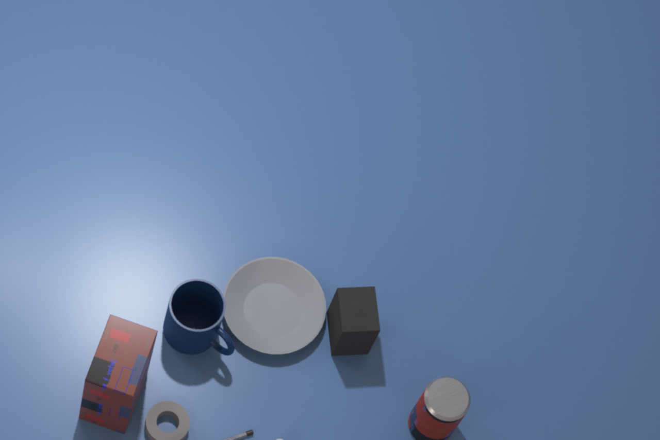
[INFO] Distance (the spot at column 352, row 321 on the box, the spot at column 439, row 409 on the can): 18 centimetres
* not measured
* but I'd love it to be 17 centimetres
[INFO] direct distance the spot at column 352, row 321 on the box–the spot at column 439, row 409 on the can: 18 centimetres
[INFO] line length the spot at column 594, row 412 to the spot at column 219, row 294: 58 centimetres
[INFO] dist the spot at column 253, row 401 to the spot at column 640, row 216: 68 centimetres
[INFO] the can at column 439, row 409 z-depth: 285 centimetres
